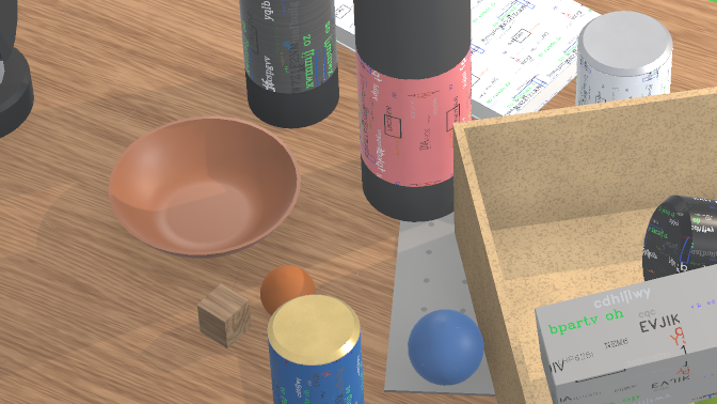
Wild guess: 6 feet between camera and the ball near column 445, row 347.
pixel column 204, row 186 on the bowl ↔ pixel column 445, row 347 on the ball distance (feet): 1
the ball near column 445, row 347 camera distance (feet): 7
